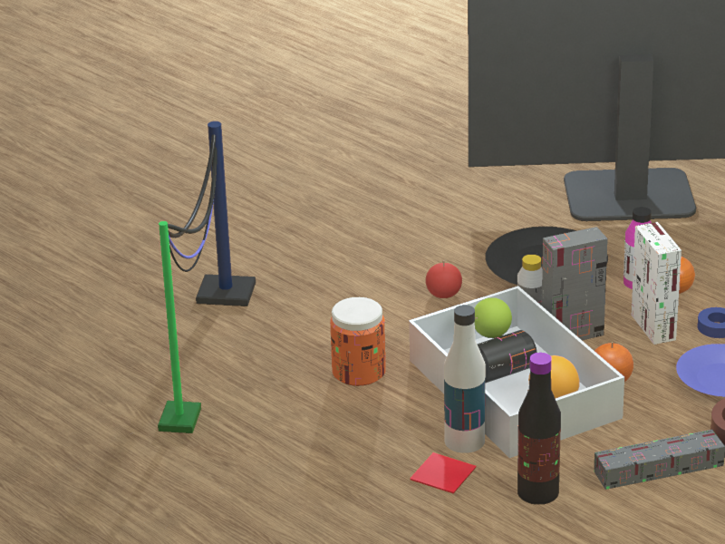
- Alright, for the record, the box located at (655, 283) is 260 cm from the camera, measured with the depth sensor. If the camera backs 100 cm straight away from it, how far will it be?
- 360 cm.
